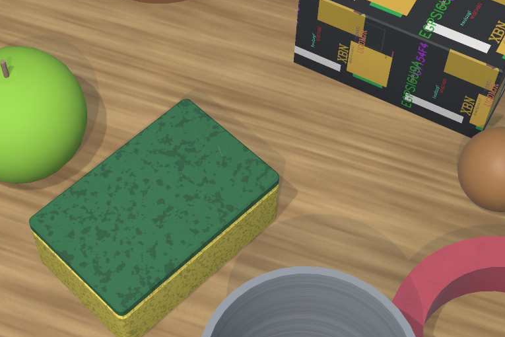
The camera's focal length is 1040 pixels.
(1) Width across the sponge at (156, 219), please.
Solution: 7.1 cm.
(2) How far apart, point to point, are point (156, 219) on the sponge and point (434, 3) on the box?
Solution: 17 cm.
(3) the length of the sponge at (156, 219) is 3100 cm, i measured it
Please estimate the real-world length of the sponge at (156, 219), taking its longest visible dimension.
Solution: About 10.1 cm, going by the photo. Is 3100 cm a typo?
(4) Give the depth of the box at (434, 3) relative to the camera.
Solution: 49.3 cm.
